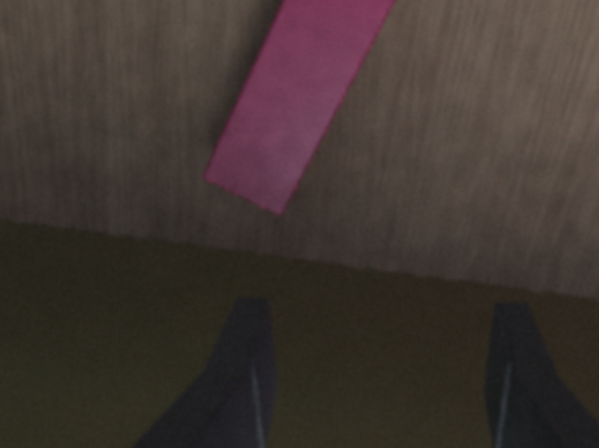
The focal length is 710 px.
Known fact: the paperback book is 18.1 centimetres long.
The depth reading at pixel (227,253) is 75.5 centimetres.
